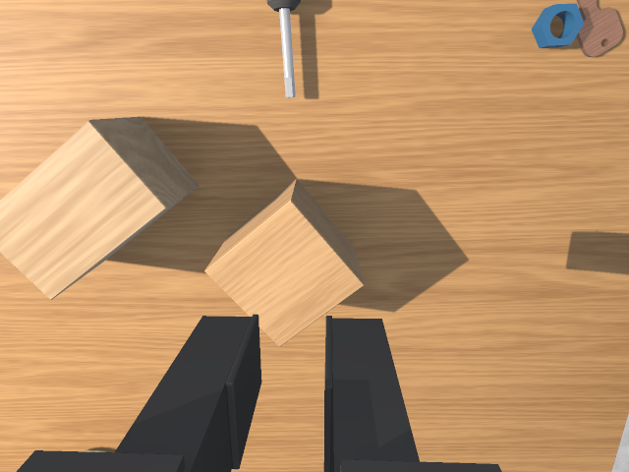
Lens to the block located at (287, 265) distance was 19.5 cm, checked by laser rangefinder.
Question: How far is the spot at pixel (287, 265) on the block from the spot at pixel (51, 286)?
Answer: approx. 12.2 cm

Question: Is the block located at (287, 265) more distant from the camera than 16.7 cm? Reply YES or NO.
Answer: YES

